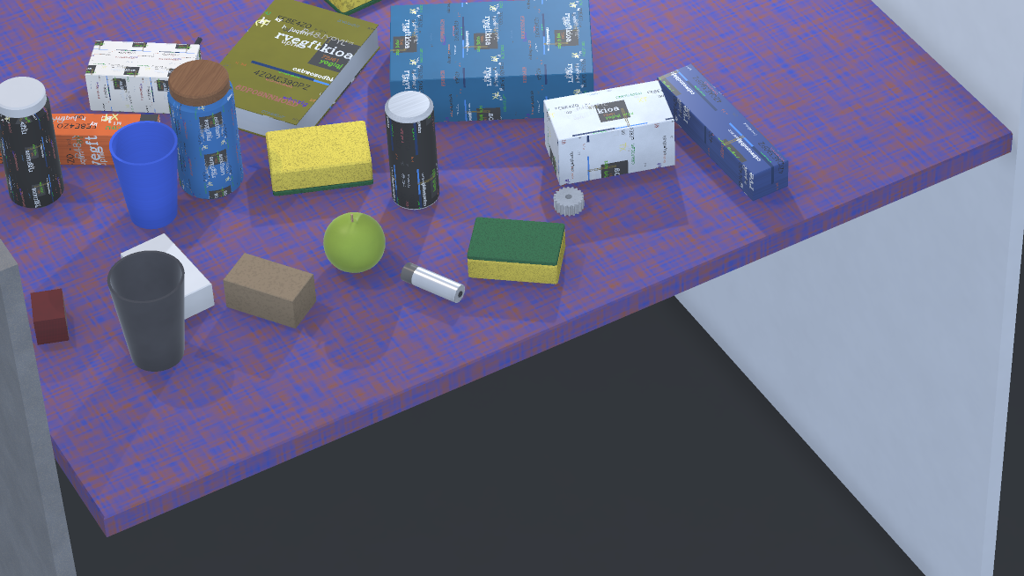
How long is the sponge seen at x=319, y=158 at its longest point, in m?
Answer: 0.11 metres
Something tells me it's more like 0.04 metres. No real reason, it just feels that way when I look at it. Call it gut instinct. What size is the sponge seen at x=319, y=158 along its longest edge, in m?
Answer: 0.11 metres
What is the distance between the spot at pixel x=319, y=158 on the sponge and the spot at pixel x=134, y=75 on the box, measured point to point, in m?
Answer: 0.25 metres
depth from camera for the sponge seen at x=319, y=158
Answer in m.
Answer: 3.68 metres
